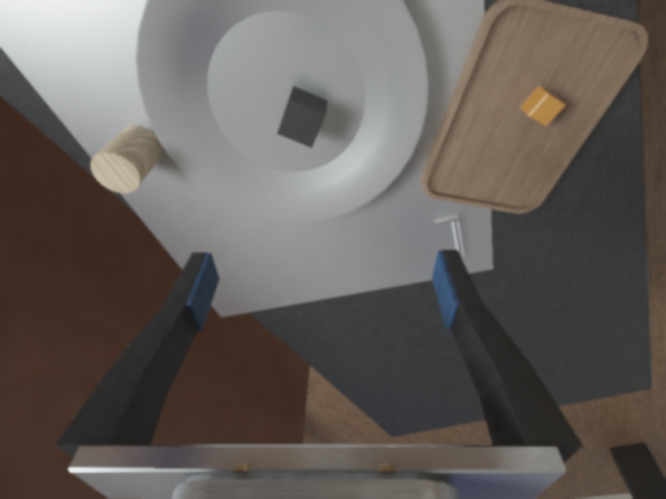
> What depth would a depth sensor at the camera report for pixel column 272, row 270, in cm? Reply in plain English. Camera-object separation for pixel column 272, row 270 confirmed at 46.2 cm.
It's 46.2 cm, as stated.
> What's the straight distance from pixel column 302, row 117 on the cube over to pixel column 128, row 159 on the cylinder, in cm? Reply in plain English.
14.9 cm
